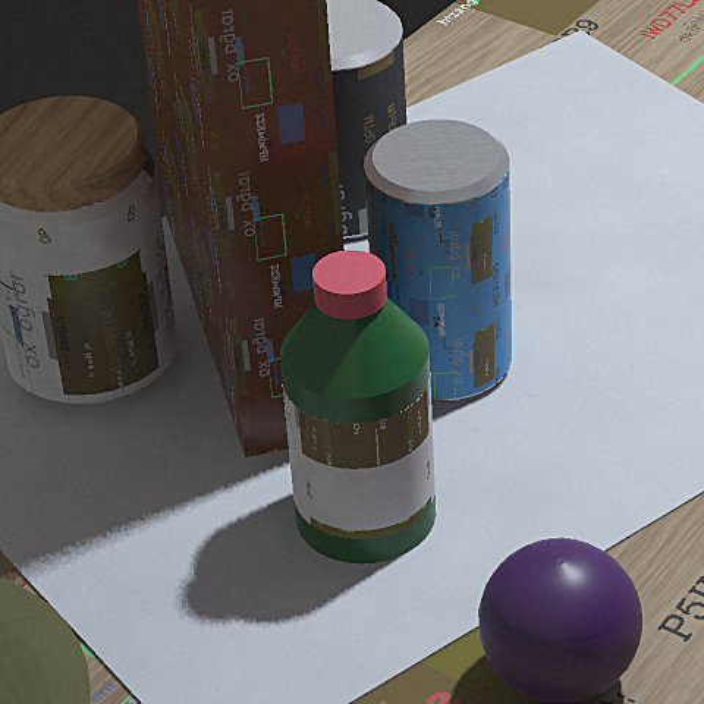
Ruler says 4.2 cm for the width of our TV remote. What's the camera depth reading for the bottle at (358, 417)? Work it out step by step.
Actual size ~ 6.1 cm
Edges: (284, 410), (429, 403)
Apparent size = sqrt((429 - 284)**2 + (410 - 403)**2) = 145 px
Focal length ~ 2240 px
Distance from the camera = focal length * actual size / apparent size = 2240 * 6.1 / 145 = 94.2 cm
